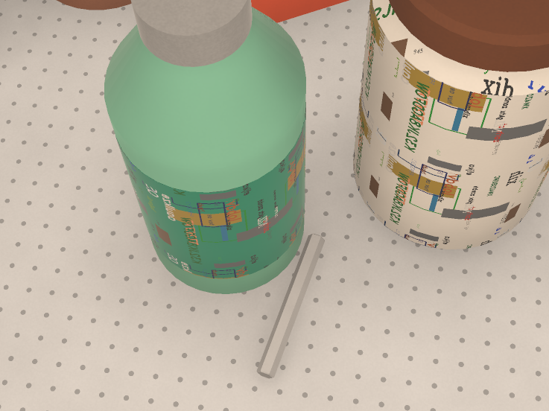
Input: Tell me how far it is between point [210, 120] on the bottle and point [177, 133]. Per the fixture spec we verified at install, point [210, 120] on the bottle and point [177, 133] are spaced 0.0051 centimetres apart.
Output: About 1 centimetre, going by the photo. Is 0.0051 centimetres a typo?
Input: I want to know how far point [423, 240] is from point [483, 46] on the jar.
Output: 11.3 centimetres
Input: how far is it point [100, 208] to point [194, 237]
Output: 7.4 centimetres
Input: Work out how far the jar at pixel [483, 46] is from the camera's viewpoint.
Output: 23.6 centimetres
